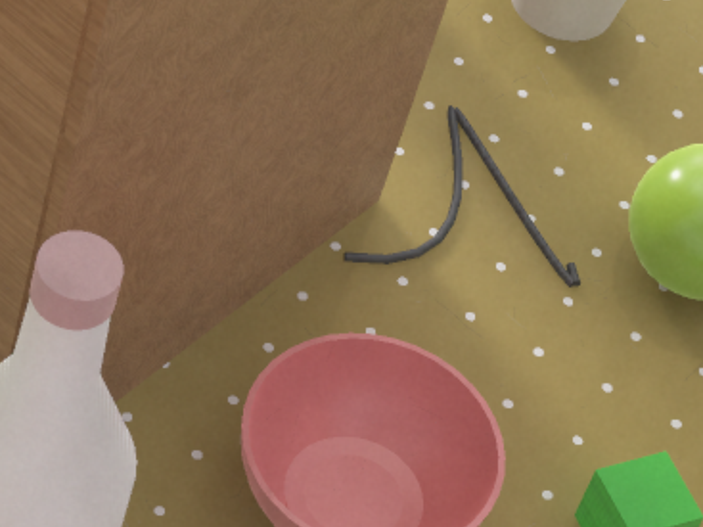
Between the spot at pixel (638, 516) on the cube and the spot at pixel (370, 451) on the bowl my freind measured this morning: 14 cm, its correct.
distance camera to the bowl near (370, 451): 166 cm
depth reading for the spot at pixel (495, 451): 162 cm
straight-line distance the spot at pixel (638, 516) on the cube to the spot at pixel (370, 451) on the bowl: 14 cm
